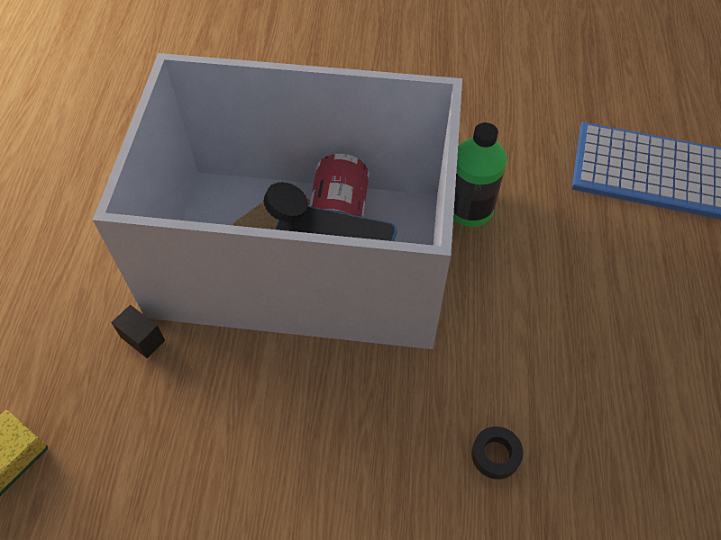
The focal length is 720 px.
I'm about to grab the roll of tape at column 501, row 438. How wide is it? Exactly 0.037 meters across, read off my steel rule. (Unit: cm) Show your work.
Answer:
Actual size = 3.7 cm (from the question)
No estimate is needed, so the answer is 3.7 cm.
